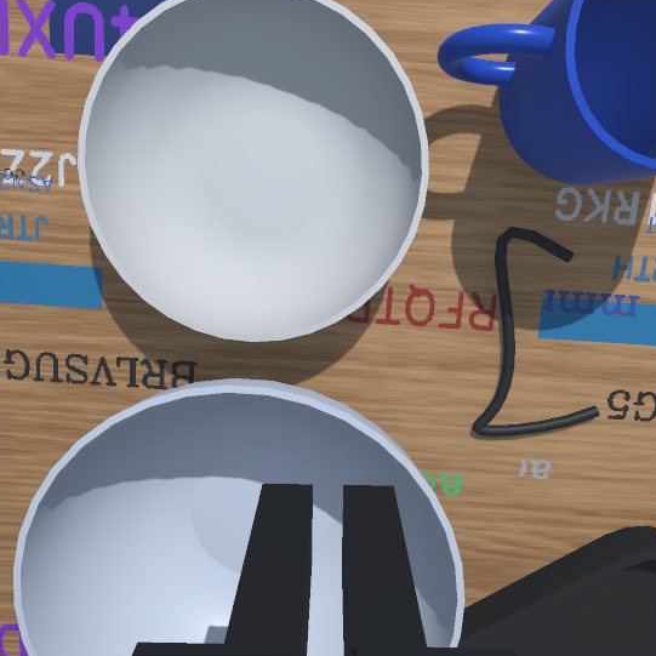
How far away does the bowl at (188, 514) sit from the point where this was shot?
The bowl at (188, 514) sits about 0.308 meters away.
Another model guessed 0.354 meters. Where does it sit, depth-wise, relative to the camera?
Looks like 0.308 meters.
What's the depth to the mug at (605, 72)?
0.265 meters from the camera.
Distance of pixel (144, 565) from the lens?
0.3 meters.
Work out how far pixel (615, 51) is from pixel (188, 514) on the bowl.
~0.309 meters
